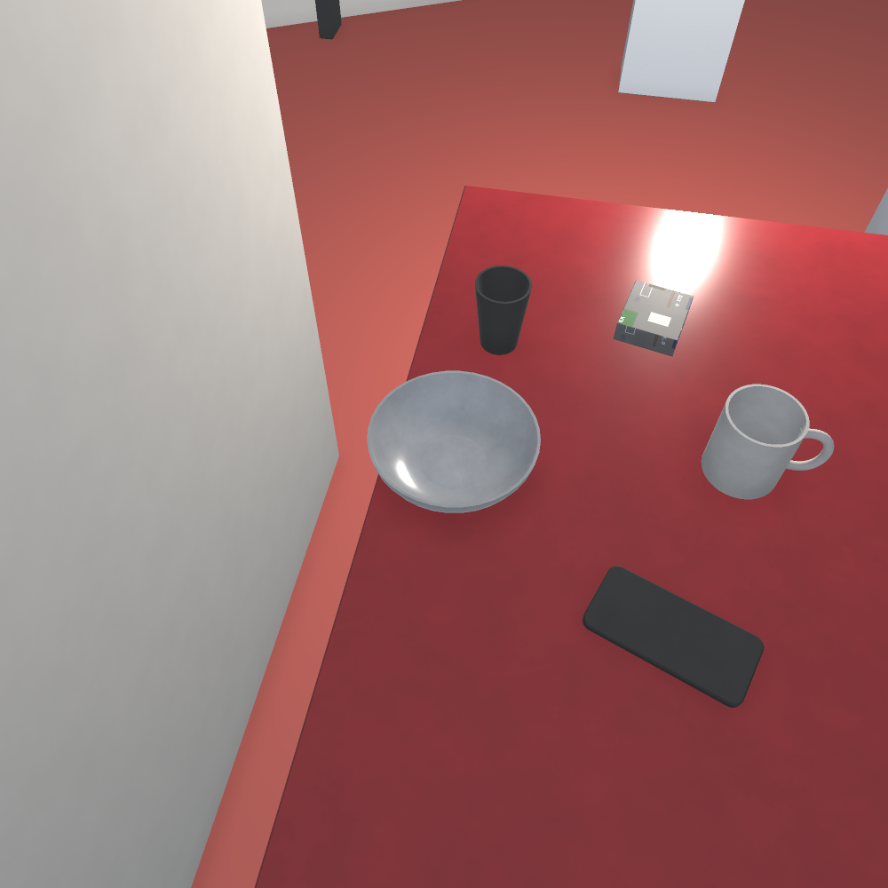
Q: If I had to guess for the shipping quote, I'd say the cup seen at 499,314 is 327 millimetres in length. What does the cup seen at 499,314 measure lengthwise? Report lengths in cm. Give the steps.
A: Depth ≈ 93.9 cm
Edge pixels: (503, 265), (503, 354)
Apparent size = 354 - 265 = 89 px
Focal length ≈ 780 px
Physical size = depth * apparent size / focal length = 93.9 * 89 / 780 = 10.7 cm
